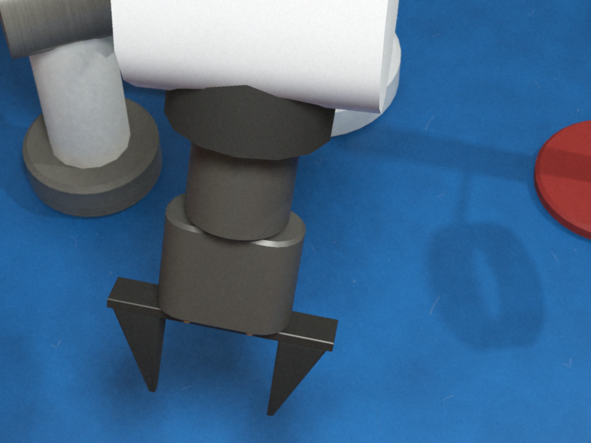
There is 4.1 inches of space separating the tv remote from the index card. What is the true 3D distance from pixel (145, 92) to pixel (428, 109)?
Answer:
9.2 inches
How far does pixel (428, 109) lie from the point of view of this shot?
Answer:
39.9 inches
